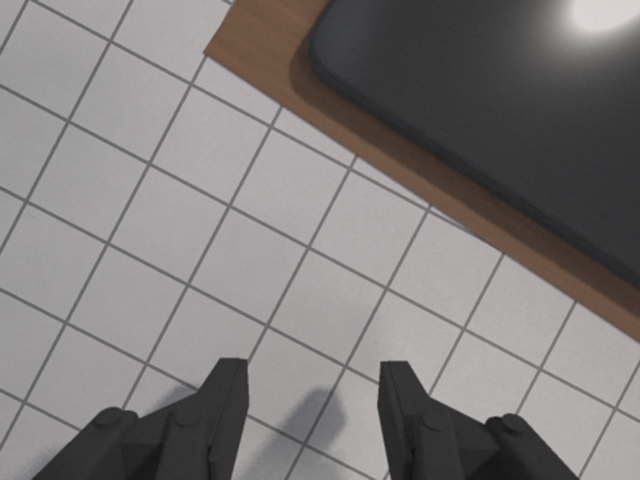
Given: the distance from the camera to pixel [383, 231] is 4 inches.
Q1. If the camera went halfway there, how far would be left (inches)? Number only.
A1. 2

